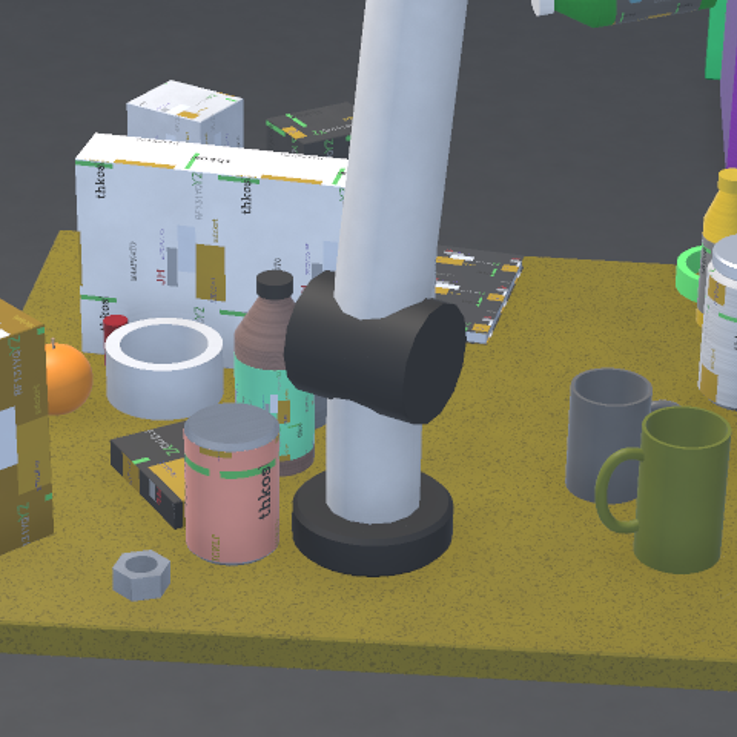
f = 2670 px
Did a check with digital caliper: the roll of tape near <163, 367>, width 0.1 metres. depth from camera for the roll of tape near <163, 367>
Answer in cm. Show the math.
Real size = 10.0 cm, as given
Edge pixels: (106, 369), (221, 369)
Size in the image = 221 - 106 = 115 px
Depth = focal length * real size / size in the image = 2670 * 10.0 / 115 = 232.2 cm
